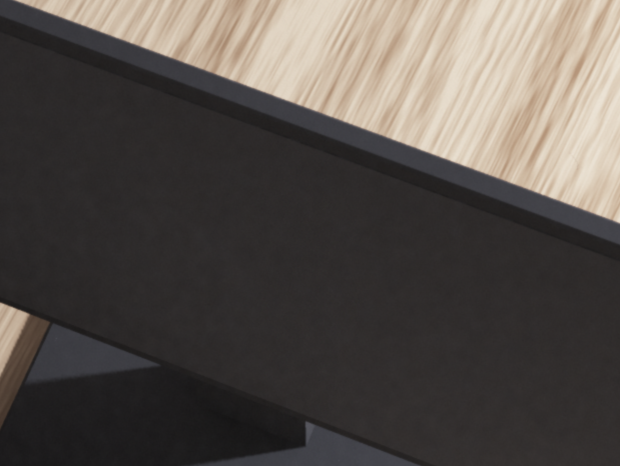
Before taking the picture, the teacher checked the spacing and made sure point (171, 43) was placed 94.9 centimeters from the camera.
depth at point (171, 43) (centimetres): 94.9
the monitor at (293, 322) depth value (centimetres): 71.2
